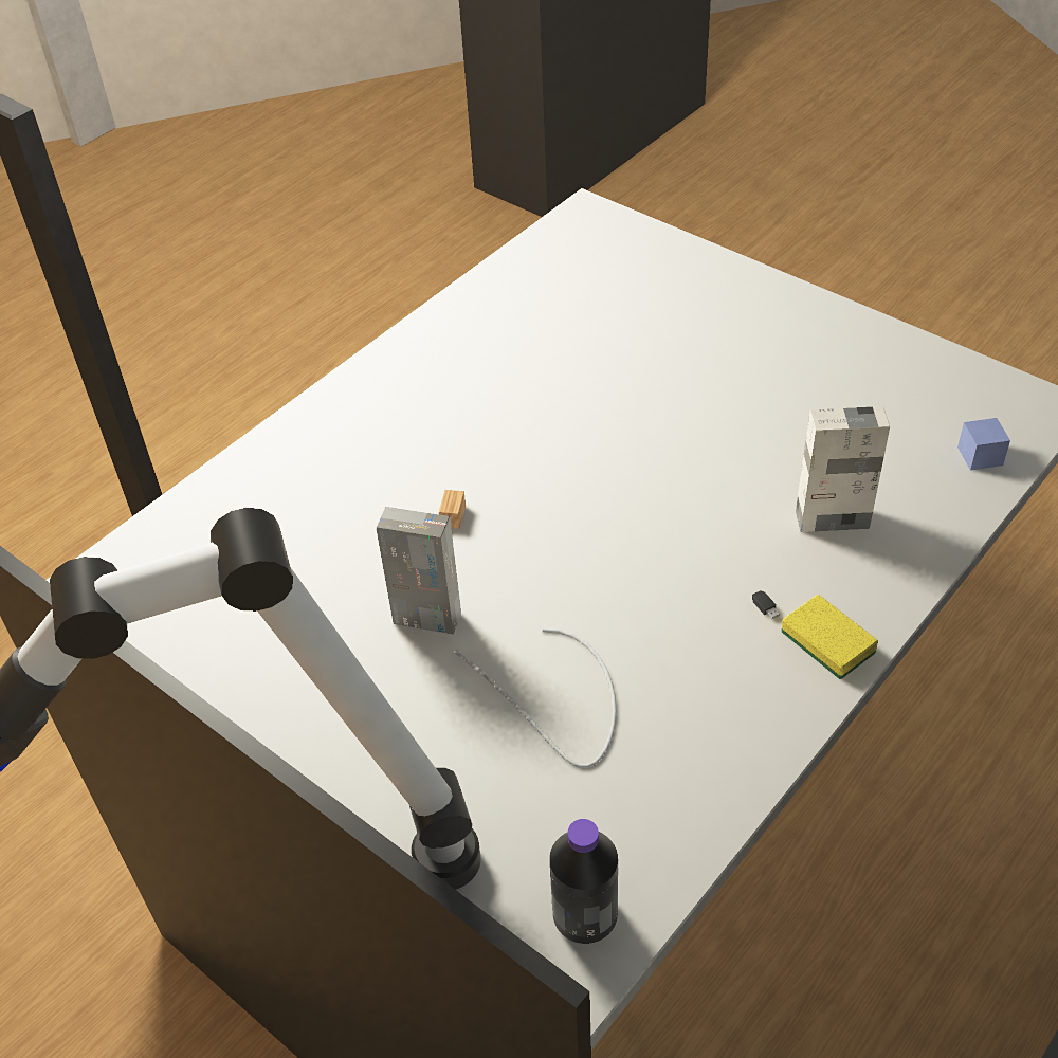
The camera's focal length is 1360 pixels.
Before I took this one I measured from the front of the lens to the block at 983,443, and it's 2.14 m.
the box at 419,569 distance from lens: 1.9 m
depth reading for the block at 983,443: 2.14 m
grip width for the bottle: 0.08 m
